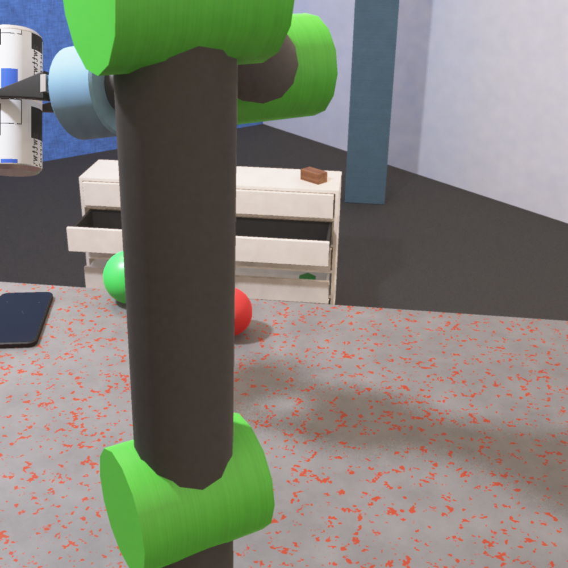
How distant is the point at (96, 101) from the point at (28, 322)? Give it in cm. 44.4 centimeters
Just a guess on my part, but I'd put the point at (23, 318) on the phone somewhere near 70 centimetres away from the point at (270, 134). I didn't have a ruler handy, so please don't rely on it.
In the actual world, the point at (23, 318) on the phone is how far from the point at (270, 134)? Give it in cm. 380.4 centimeters
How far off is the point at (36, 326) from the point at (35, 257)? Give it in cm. 209.2 centimeters
